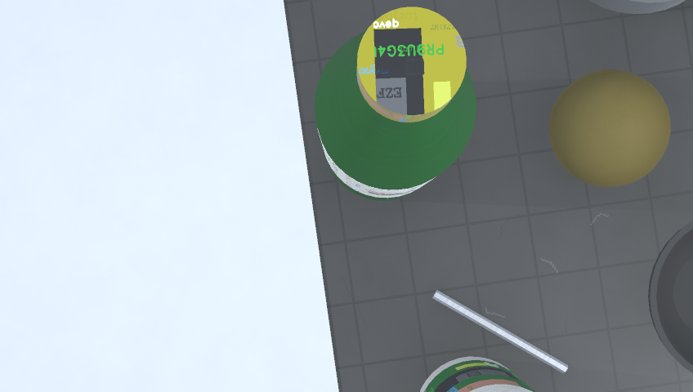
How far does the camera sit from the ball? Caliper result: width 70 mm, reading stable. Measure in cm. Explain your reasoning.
Actual size ≈ 7.0 cm (given)
Opposite edges: (549, 128), (670, 128)
Size in the image = 670 - 549 = 121 px
Focal length ≈ 970 px
Distance = focal length × actual size / size in the image = 970 × 7.0 / 121 = 56.1 cm
